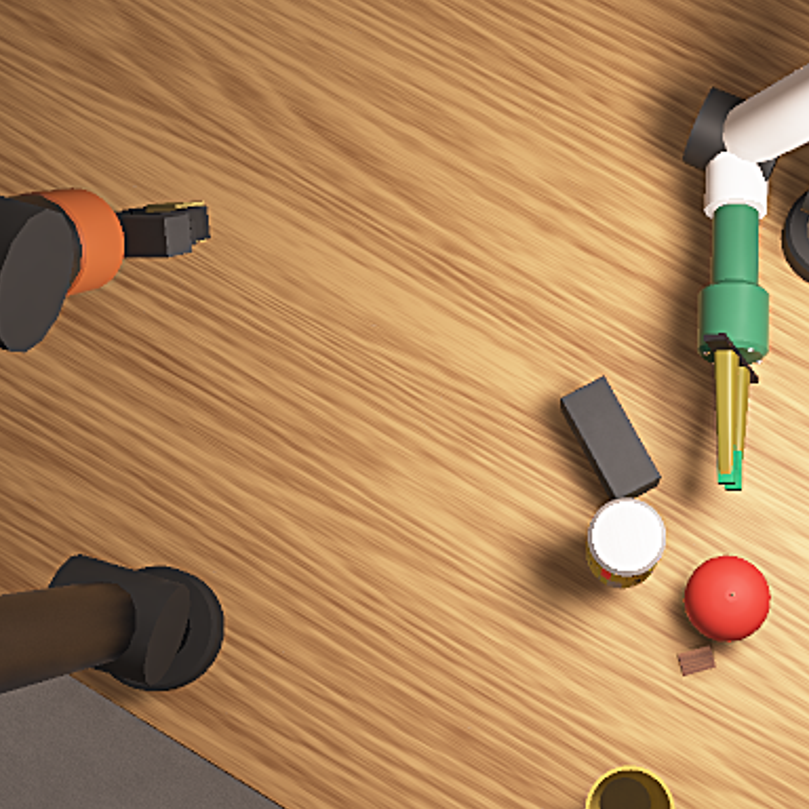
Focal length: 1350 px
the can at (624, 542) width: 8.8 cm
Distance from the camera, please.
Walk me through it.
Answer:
Real span ≈ 8.8 cm (your figure)
Endpoints: (588, 542), (664, 542)
Span in the image = 664 - 588 = 76 px
Distance from the camera = focal length × real span / span in the image = 1350 × 8.8 / 76 = 156.3 cm
